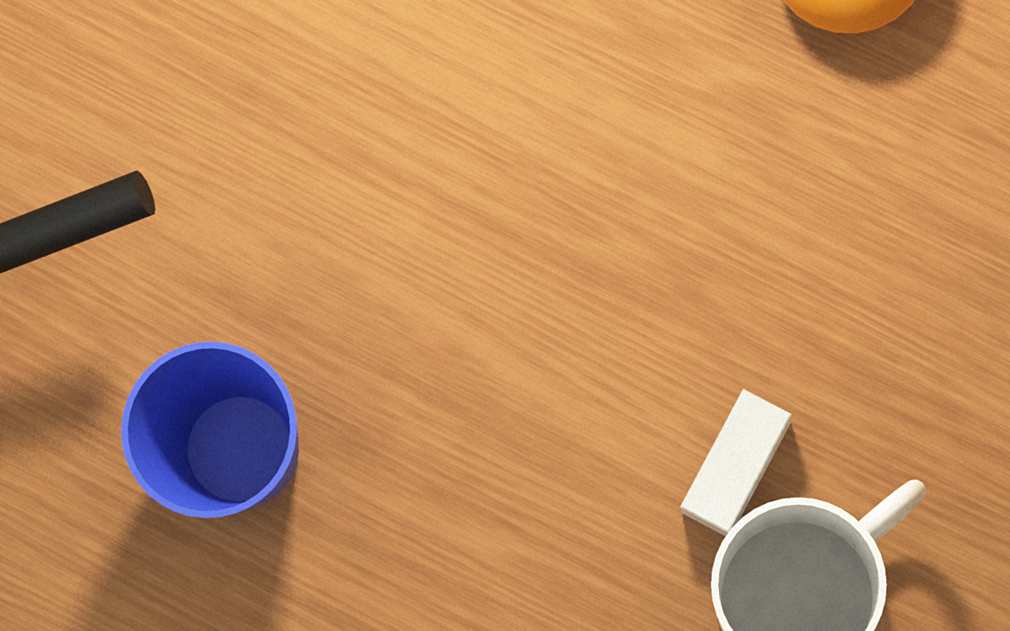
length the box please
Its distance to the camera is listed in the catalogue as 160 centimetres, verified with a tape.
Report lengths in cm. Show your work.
Depth = 160.0 cm (from the question)
Edge pixels: (704, 524), (768, 402)
Apparent span = sqrt((768 - 704)^2 + (524 - 402)^2) = 138 px
Focal length ≈ 3560 px
True span = depth * apparent span / focal length = 160.0 * 138 / 3560 = 6.2 cm
